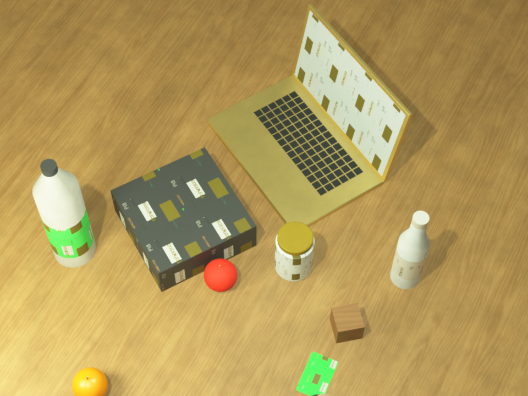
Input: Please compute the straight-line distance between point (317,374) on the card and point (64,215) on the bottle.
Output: 0.57 m
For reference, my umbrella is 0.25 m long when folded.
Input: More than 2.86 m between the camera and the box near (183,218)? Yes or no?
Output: no
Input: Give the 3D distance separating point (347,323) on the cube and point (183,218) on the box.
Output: 0.39 m
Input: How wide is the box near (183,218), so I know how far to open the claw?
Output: 0.23 m
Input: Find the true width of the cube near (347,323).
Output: 0.06 m
